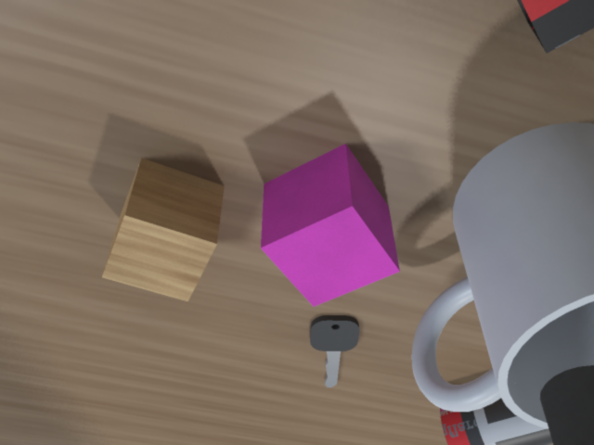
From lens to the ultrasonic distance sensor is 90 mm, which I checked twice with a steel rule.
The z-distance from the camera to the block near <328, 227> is 230 mm.
